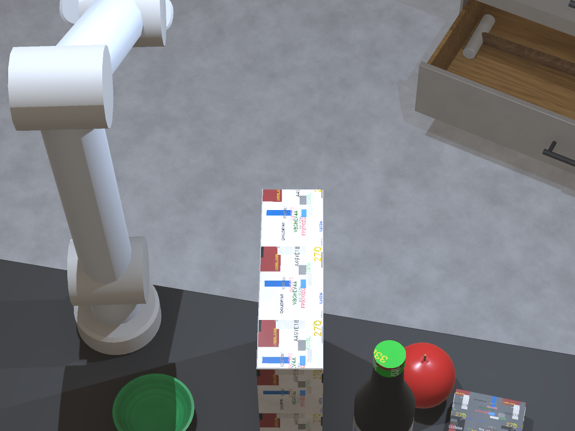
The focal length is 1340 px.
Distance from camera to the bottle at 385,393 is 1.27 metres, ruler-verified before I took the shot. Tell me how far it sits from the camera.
1.27 metres
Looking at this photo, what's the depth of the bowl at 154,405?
1.47 metres
